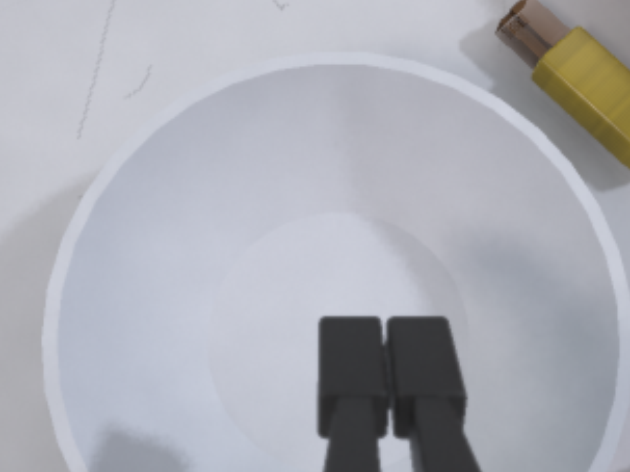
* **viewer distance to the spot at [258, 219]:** 19 cm
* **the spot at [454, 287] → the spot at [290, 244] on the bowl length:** 4 cm
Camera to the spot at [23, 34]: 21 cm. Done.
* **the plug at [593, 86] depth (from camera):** 19 cm
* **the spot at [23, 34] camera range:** 21 cm
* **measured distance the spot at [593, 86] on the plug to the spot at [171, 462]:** 13 cm
